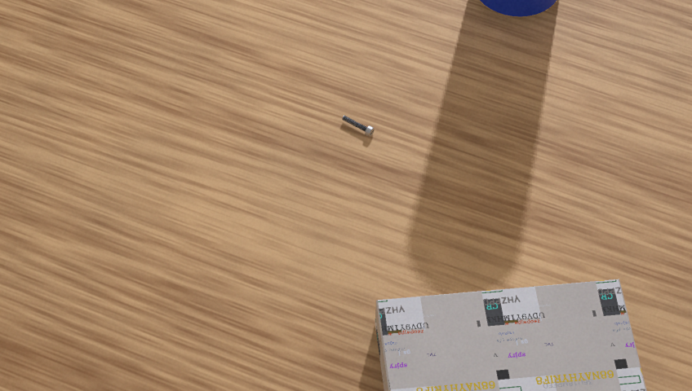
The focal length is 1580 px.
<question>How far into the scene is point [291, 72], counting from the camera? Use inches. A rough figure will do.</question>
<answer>36 inches</answer>
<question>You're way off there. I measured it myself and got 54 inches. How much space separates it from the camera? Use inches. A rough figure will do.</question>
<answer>54 inches</answer>
